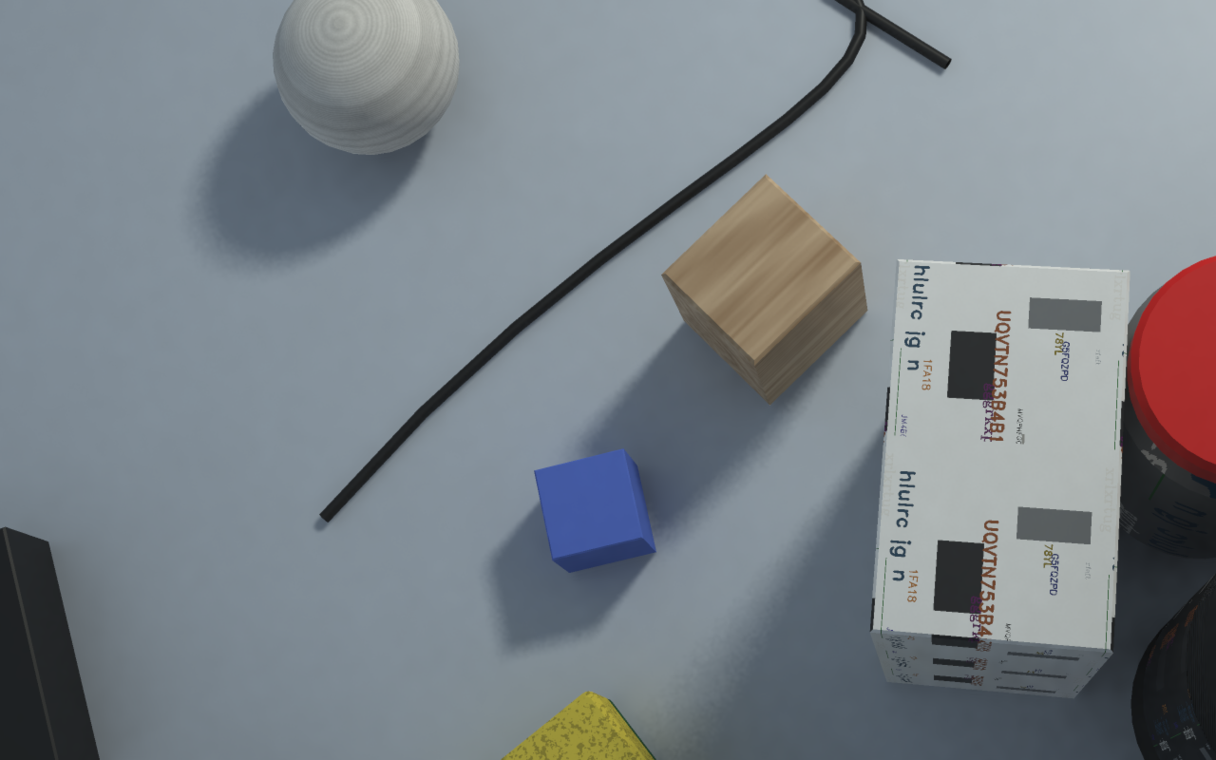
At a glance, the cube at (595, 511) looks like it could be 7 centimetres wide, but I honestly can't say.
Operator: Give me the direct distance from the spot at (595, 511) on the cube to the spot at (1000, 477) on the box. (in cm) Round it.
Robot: Close to 18 centimetres.
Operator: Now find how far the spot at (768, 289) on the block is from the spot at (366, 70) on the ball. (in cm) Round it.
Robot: About 16 centimetres.
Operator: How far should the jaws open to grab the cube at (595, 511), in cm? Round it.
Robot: I'd put it at 3 centimetres.
